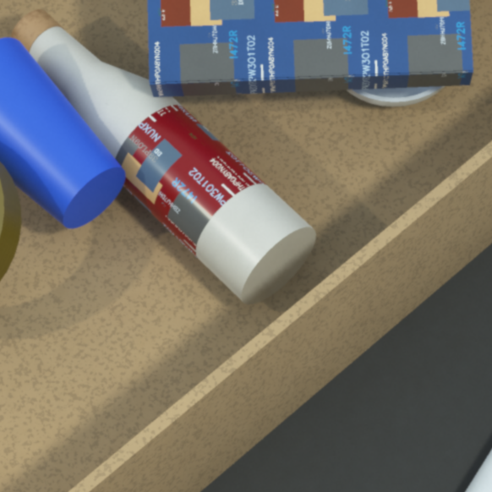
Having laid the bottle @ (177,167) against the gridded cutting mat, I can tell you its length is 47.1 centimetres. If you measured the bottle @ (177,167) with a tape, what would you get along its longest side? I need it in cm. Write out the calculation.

Real span = 47.1 cm (from the question)
No estimate is needed, so the answer is 47.1 cm.
